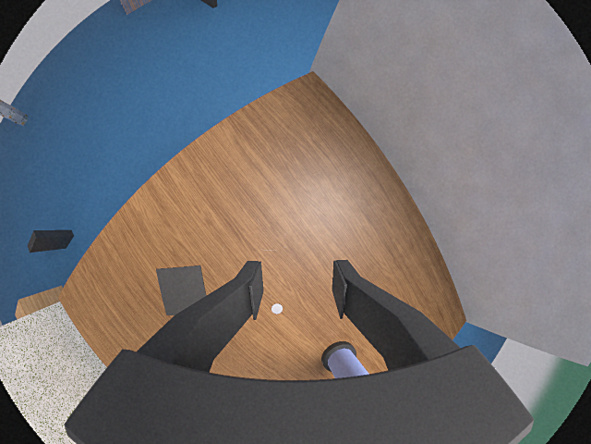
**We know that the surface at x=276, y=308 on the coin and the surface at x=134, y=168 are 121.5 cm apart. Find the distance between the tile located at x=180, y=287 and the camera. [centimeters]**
The camera is 33 cm from the tile located at x=180, y=287.

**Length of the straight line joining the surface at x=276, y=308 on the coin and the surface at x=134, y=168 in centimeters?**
121.5 cm

